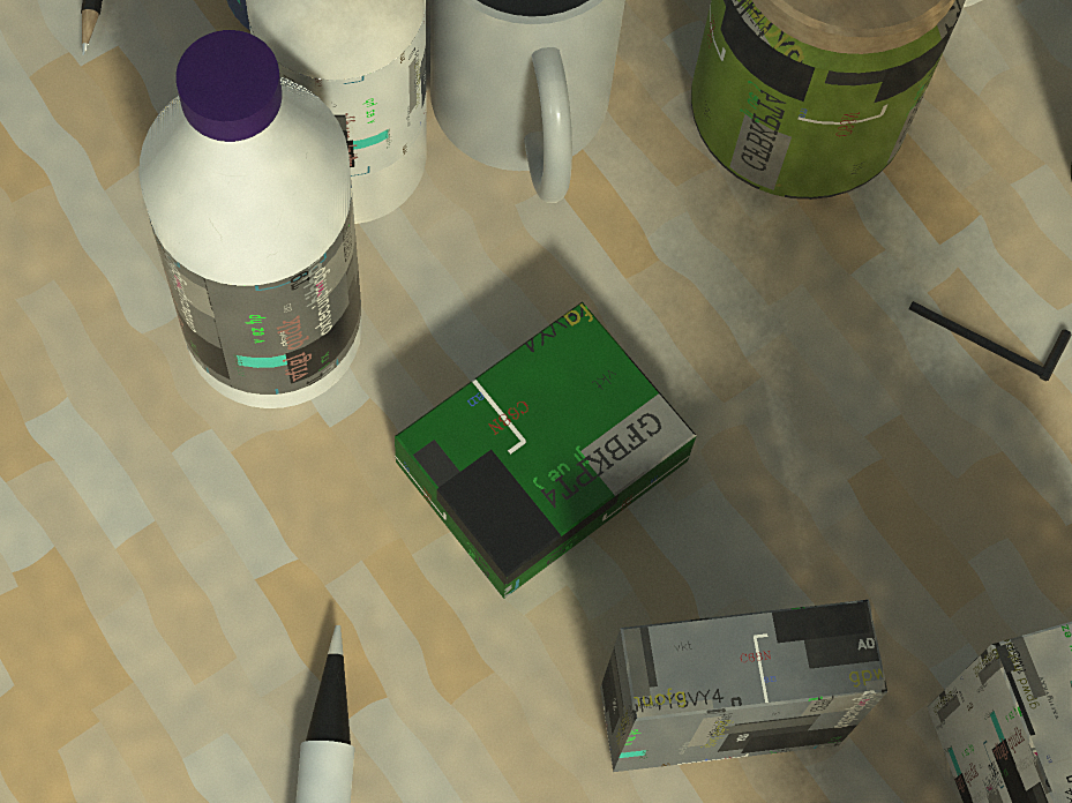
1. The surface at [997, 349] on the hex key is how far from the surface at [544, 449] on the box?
Roughly 17.7 centimetres.
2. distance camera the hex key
The camera is 78.6 centimetres from the hex key.
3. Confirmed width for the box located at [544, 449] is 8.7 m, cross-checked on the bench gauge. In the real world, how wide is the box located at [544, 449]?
That 8.7 m doesn't fit this picture. I'd estimate 8.7 centimetres.
